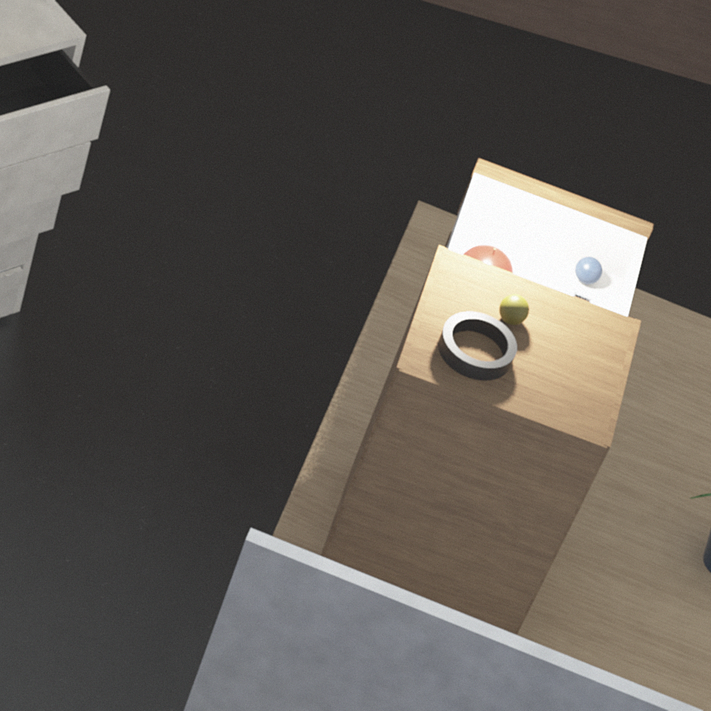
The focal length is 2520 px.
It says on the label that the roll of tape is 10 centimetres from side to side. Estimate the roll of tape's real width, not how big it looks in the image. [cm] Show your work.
Real span: about 10.0 cm (given)
Answer: 10.0 cm
